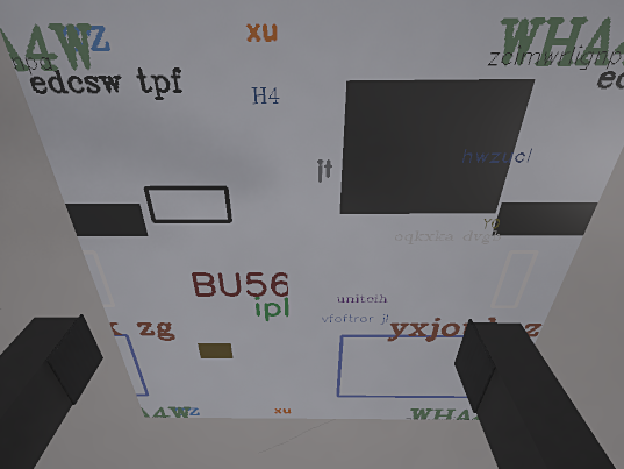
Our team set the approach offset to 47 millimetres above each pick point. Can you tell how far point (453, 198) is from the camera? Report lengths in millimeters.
144 millimetres.

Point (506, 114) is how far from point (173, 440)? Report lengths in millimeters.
247 millimetres.

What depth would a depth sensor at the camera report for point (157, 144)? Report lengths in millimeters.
132 millimetres.

